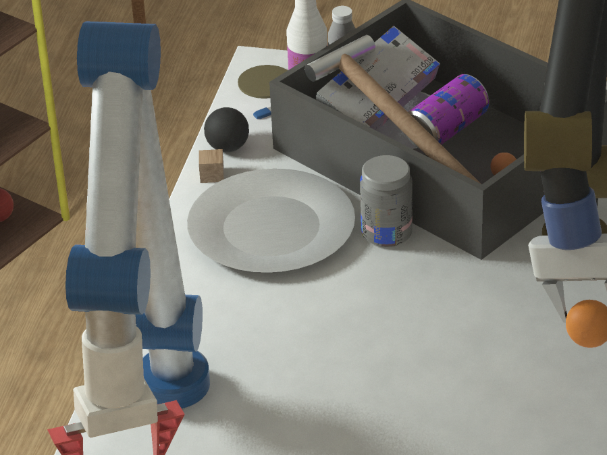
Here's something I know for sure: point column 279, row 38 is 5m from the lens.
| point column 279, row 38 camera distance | 5m |
